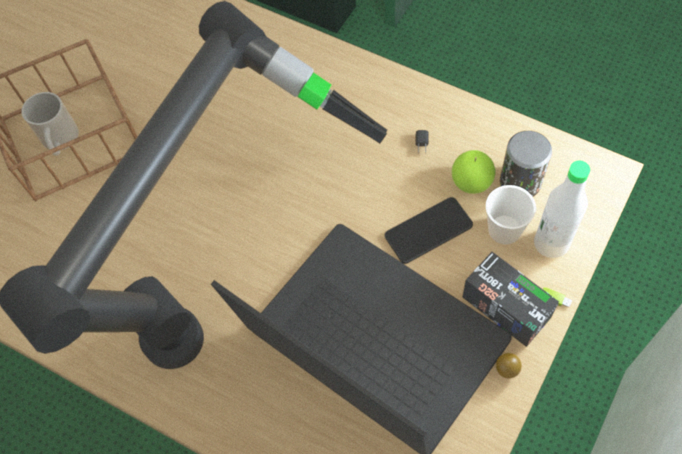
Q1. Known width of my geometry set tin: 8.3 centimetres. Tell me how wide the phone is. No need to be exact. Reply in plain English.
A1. Approximately 7 centimetres.

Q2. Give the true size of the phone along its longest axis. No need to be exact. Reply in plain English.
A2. I'd put the phone at 14 centimetres.

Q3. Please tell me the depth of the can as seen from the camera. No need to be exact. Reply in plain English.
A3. Approximately 129 centimetres.

